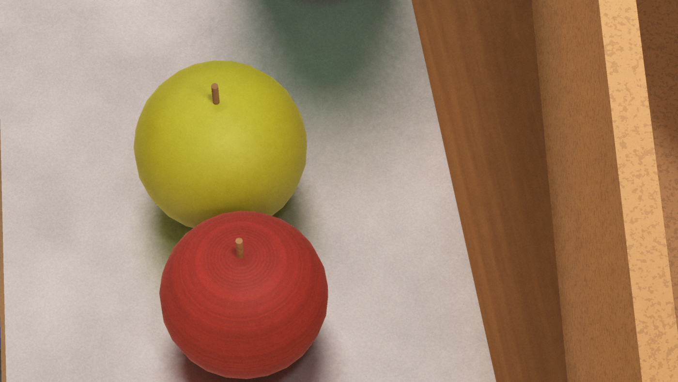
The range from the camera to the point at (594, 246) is 0.71 m.
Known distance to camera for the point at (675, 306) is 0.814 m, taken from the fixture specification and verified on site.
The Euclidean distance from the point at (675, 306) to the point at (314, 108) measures 0.163 m.
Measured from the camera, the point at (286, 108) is 0.807 m away.
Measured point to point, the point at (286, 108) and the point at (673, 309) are 0.225 m apart.
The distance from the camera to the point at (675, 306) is 0.814 m.
